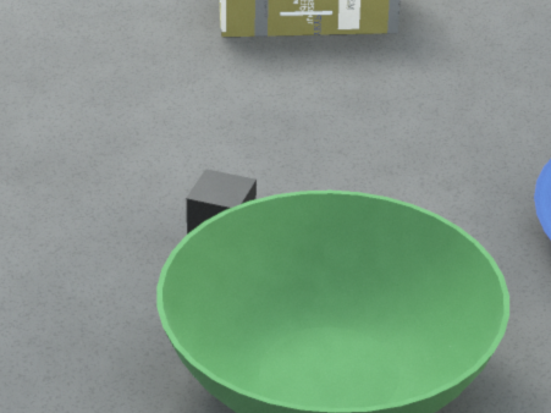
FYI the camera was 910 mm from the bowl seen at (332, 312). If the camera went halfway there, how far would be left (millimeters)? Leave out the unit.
455

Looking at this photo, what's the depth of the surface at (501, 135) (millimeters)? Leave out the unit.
1073

